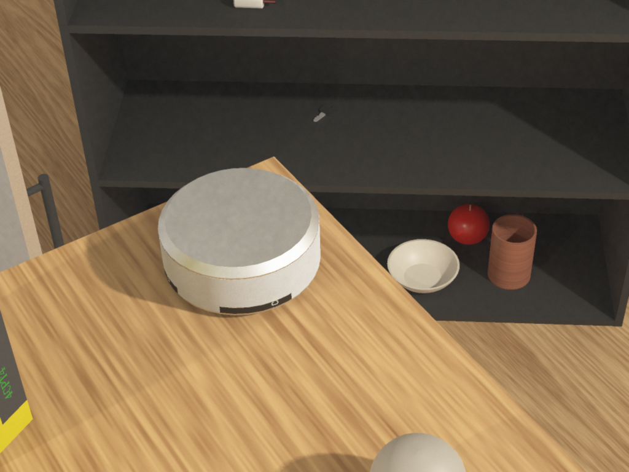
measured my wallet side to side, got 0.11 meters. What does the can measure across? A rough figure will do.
0.08 meters
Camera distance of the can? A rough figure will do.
0.61 meters
